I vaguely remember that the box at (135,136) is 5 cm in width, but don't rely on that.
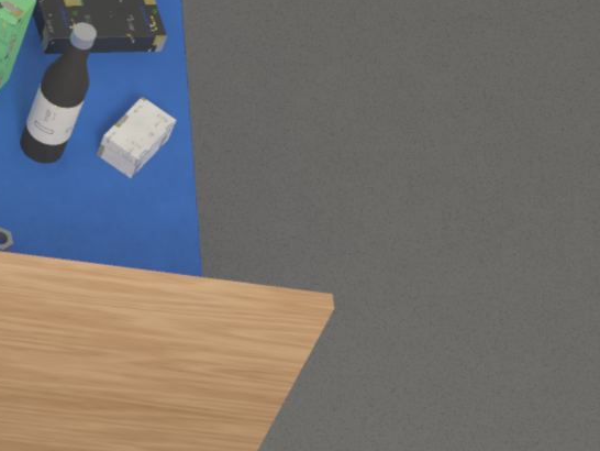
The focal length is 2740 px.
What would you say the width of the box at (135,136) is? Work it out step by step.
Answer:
Distance ≈ 362.9 cm
Endpoints: (119, 120), (153, 154)
Size in pixels = √((153 − 119)² + (154 − 120)²) = 48 px
Real size = distance × size in pixels ÷ focal length = 362.9 × 48 ÷ 2740 = 6.4 cm
